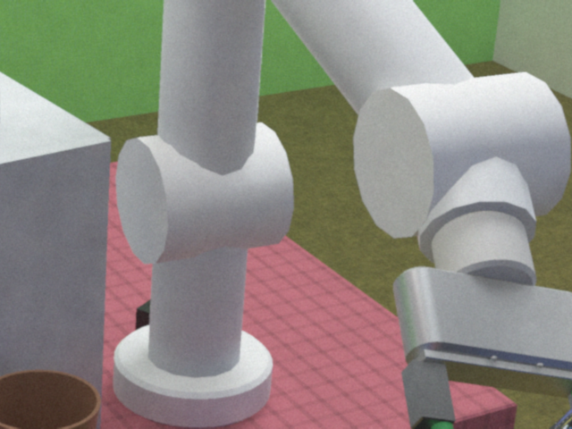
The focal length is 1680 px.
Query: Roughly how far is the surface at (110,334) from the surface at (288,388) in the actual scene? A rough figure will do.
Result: 18 cm
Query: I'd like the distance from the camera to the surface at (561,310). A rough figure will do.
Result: 110 cm
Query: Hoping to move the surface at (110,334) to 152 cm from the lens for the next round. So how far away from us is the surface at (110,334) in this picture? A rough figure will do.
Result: 154 cm
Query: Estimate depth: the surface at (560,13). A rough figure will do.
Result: 471 cm
